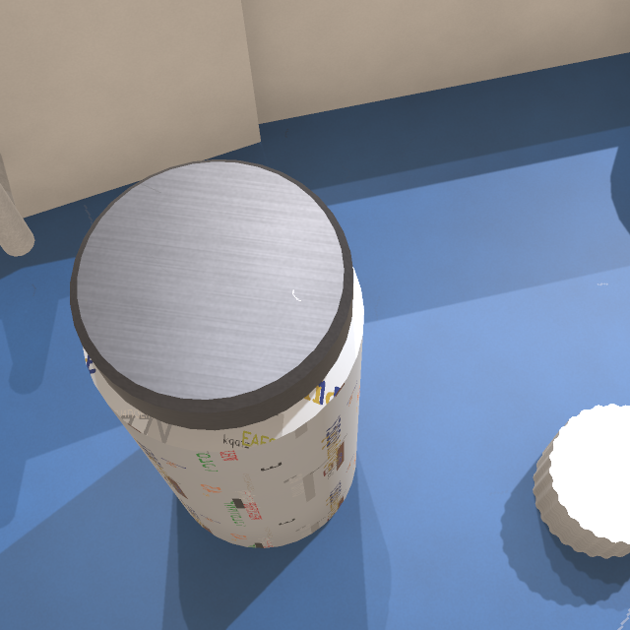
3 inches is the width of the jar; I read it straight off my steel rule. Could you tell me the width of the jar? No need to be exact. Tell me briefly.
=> 3 inches
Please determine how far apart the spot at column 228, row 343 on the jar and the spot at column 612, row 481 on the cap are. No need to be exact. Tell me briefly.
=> Straight line: 8 inches.
